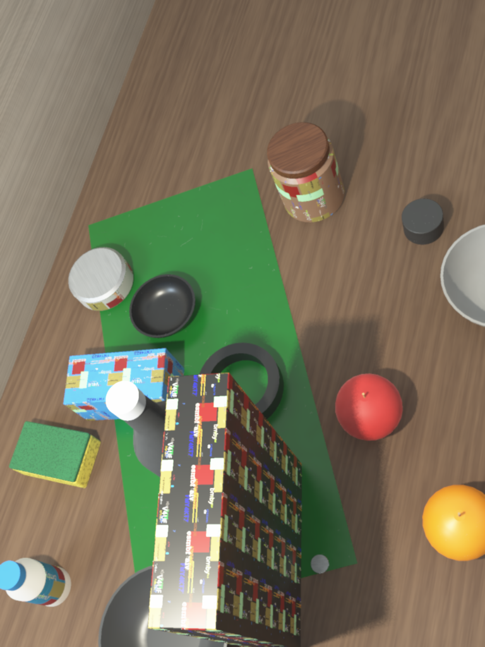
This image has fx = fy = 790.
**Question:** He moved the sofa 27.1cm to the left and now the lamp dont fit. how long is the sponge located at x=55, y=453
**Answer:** Around 10.1cm, longest side.

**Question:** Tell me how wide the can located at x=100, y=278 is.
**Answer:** Something like 8.3cm.

